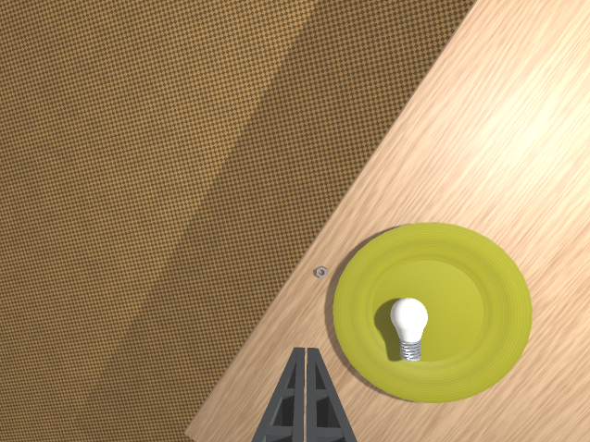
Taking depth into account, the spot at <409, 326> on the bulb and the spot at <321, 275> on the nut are 12.5 centimeters apart.
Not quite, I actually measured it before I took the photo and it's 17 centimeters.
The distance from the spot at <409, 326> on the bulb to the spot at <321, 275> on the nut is 17 centimeters.
